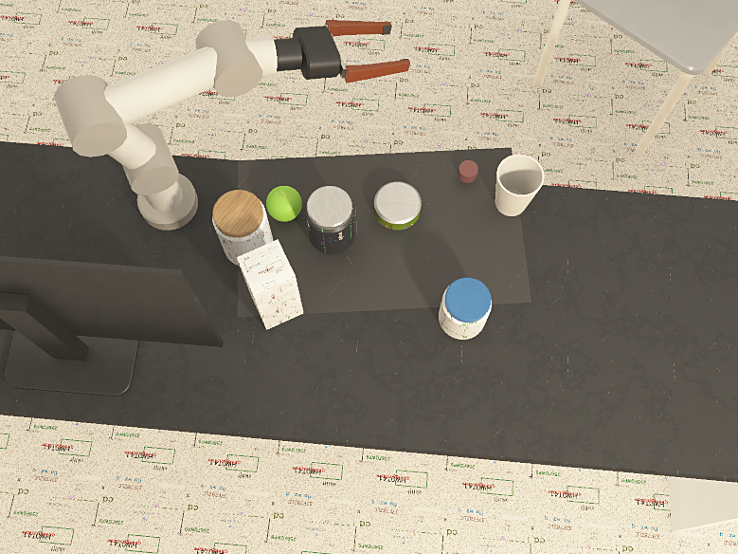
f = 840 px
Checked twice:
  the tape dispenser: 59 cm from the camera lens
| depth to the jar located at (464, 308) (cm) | 136 |
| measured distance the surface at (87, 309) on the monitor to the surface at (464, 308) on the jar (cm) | 59 |
